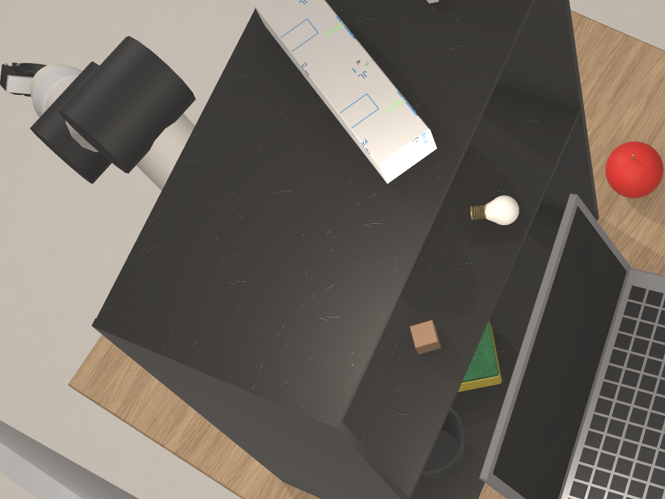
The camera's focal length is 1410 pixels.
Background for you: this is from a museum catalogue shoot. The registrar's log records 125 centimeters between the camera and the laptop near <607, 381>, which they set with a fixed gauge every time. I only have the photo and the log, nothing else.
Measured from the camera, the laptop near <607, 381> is 125 centimeters away.
